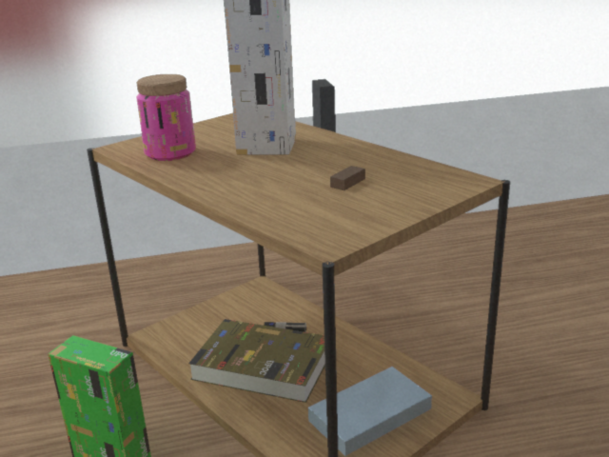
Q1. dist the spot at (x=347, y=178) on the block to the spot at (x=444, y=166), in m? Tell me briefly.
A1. About 0.137 metres, straight-line.

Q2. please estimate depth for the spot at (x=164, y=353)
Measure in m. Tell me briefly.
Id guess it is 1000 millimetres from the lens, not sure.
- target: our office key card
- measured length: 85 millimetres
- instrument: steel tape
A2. Maybe 1.018 metres.

